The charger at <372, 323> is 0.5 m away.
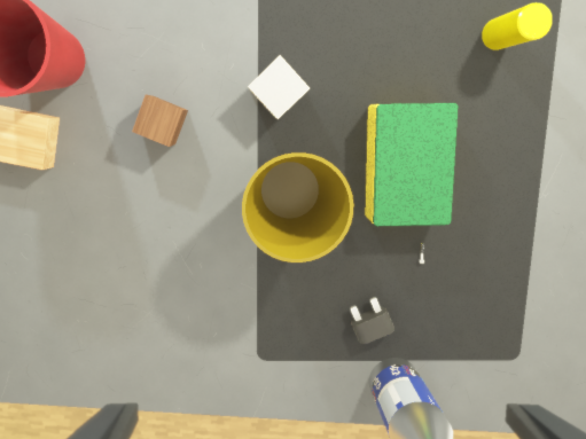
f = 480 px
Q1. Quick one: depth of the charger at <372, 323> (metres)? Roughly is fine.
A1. 0.5 m.

